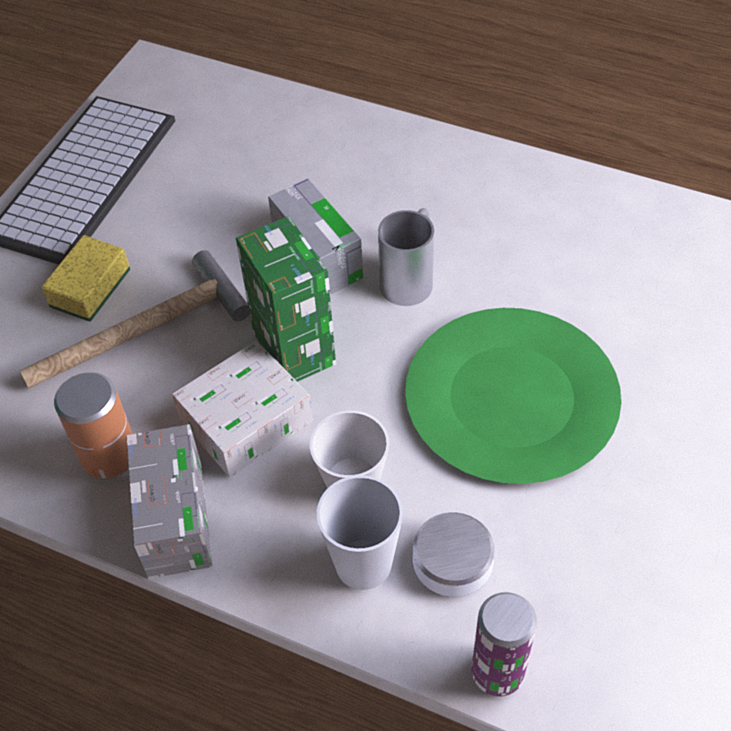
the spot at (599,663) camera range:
110 cm.
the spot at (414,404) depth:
127 cm.
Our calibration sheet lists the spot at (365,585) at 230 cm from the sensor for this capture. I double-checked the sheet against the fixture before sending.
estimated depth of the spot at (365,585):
230 cm.
